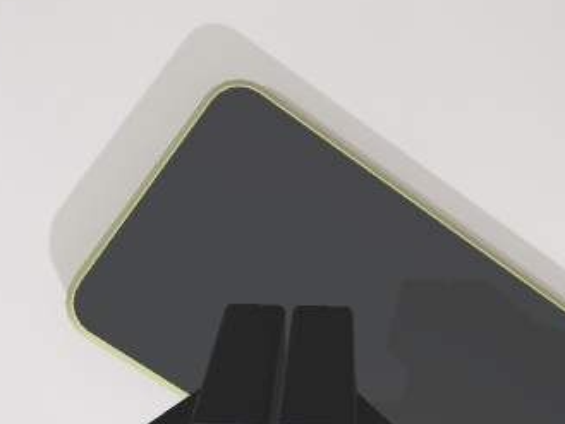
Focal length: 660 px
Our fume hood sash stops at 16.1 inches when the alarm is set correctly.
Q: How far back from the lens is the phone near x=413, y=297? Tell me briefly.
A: Approximately 6.5 inches.
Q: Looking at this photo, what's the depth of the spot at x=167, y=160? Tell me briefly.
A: Looks like 6.2 inches.
